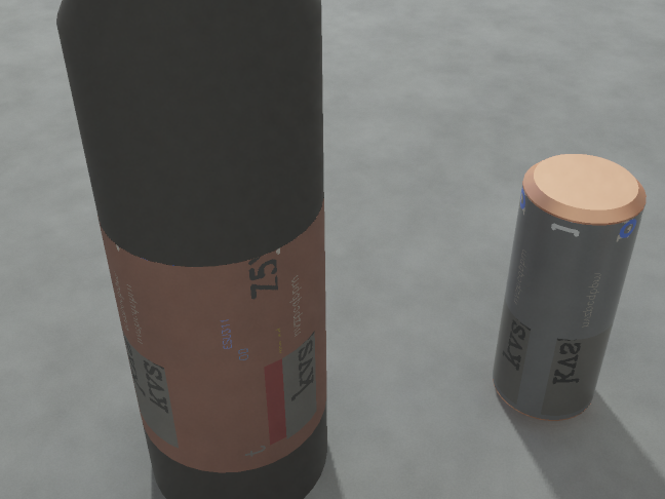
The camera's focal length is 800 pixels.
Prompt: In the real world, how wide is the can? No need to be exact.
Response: 5 centimeters.

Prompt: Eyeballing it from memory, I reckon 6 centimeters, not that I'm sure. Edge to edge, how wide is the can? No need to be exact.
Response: 5 centimeters.

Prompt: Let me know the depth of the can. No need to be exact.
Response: 36 centimeters.

